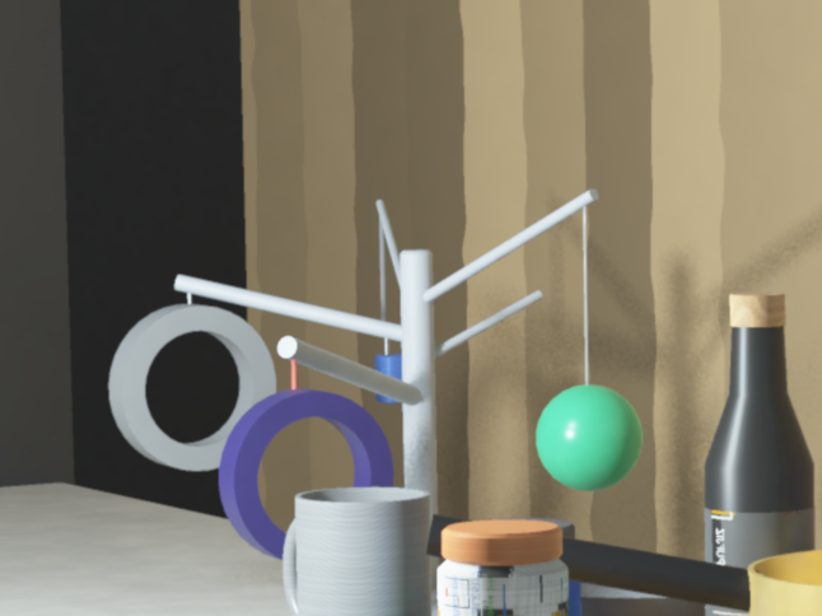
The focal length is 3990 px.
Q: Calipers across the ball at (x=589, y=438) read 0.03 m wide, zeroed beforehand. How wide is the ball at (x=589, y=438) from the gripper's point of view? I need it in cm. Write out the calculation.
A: Actual size = 3.0 cm (given)
No estimate is needed, so the answer is 3.0 cm.
